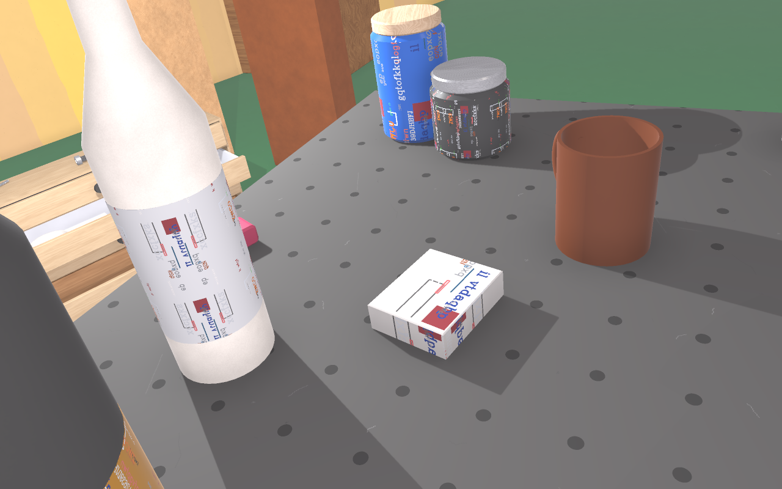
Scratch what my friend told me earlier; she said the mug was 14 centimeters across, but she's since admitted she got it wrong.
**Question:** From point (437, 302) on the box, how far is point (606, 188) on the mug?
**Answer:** 15.6 centimeters

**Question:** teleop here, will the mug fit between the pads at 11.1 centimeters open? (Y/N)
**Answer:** Y

